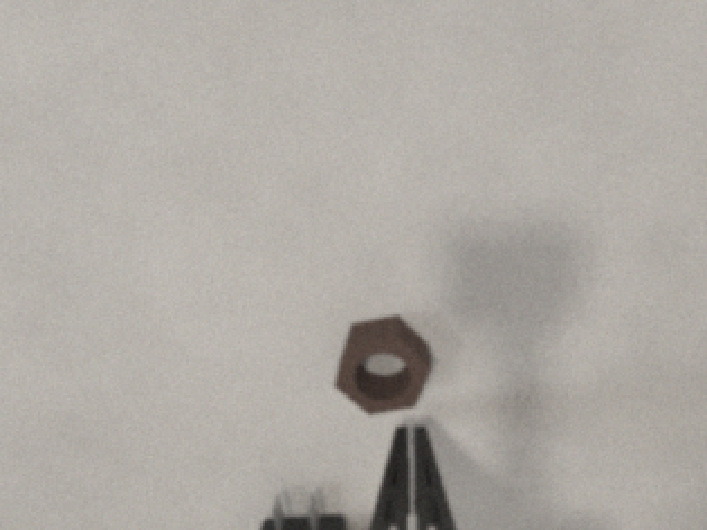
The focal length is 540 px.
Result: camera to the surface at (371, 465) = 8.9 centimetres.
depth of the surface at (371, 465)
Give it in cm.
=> 8.9 centimetres
